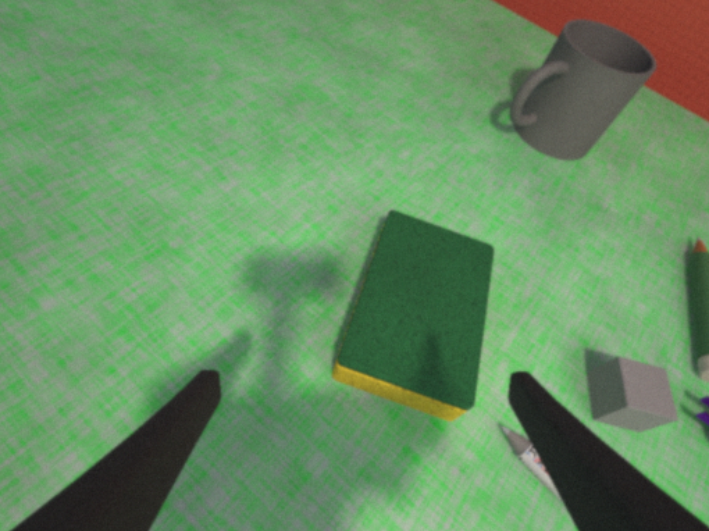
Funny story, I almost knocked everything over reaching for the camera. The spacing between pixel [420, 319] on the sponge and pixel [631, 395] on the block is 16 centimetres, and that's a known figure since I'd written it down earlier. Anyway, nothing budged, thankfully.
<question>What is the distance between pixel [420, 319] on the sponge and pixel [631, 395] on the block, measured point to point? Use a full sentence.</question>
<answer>Measured in 3D, the distance from pixel [420, 319] on the sponge to pixel [631, 395] on the block is 16 centimetres.</answer>
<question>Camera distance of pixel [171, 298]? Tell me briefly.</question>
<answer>Pixel [171, 298] has a depth from the camera of 31.6 centimetres.</answer>
